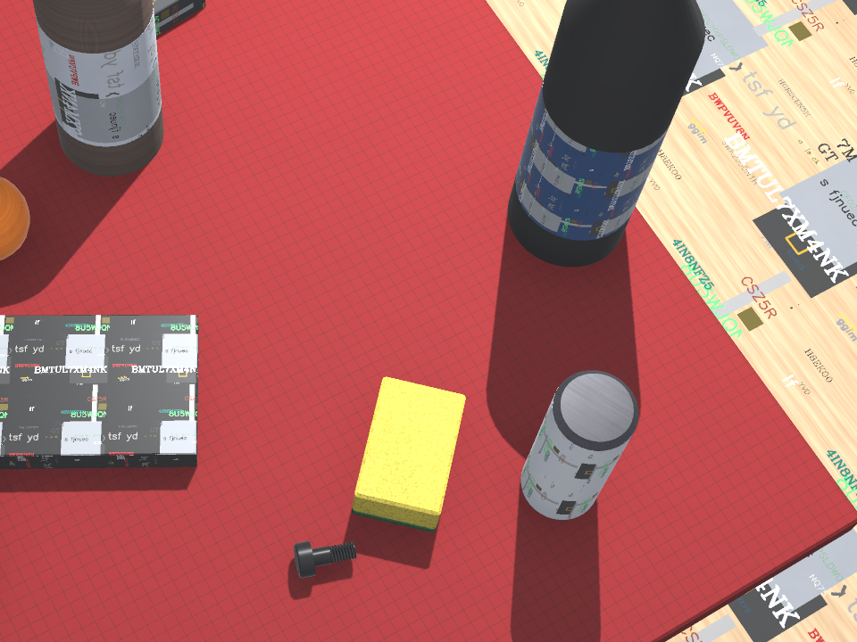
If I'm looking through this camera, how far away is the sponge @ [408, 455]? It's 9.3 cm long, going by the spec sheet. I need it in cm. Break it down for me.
Actual span = 9.3 cm (your figure)
Endpoints: (393, 523), (425, 386)
Span in the image = sqrt((425 - 393)**2 + (523 - 386)**2) = 141 px
Focal length ~ 1590 px
Distance = focal length * actual span / span in the image = 1590 * 9.3 / 141 = 104.9 cm
